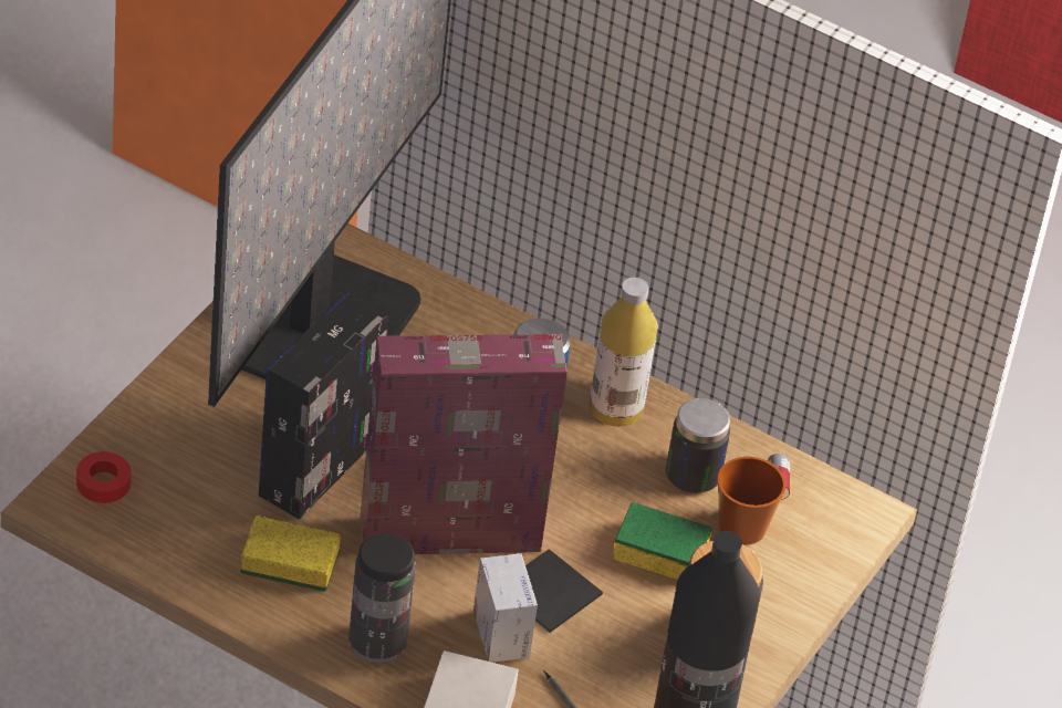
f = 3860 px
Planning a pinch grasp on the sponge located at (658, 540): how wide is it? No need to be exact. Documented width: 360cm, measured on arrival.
I think there's been a mix-up: it looks like 9cm, not 360cm.
